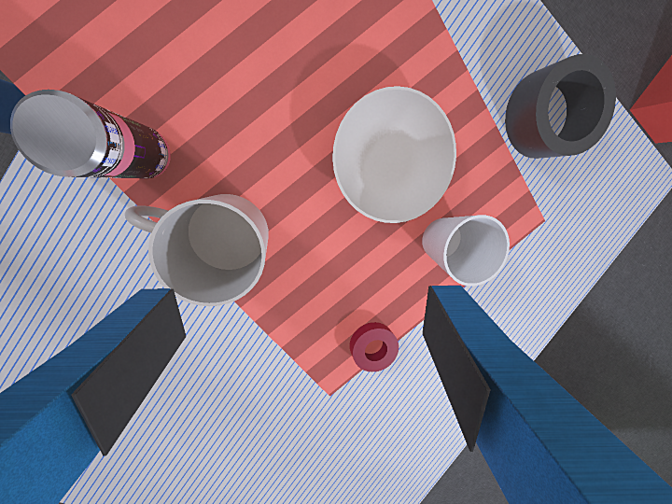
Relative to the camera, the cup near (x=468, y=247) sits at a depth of 0.394 m.
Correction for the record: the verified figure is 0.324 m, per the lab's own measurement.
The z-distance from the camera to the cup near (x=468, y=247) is 0.324 m.
